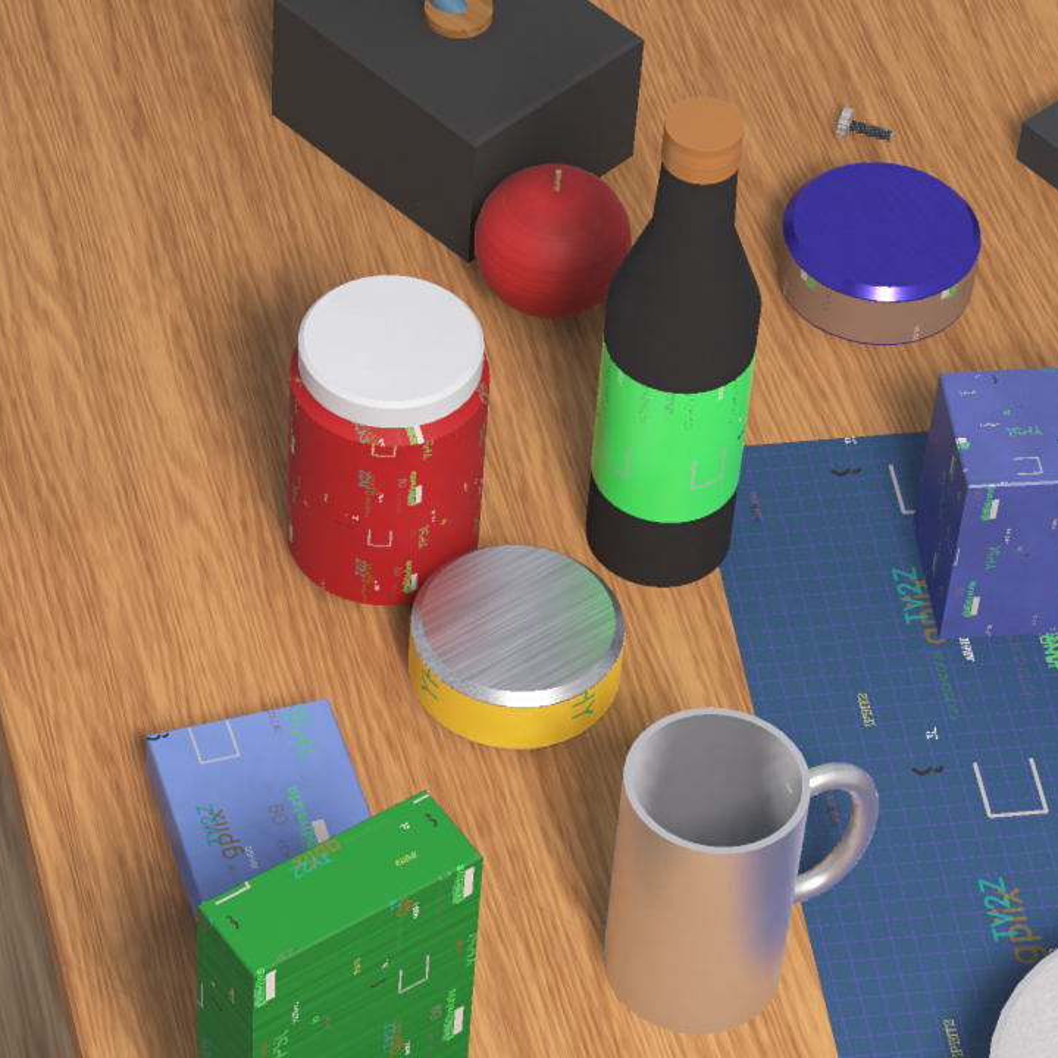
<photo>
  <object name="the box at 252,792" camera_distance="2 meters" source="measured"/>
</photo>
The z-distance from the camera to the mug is 1.88 meters.
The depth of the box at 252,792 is 2 meters.
